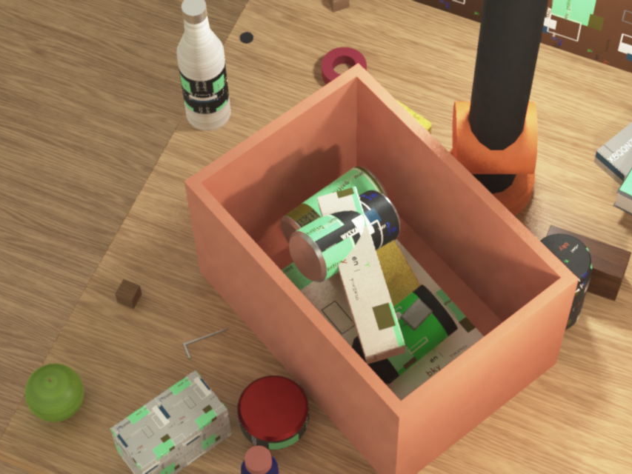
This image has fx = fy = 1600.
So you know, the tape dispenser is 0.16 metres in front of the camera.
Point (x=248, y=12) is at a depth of 2.23 metres.
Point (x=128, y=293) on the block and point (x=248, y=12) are 0.47 metres apart.
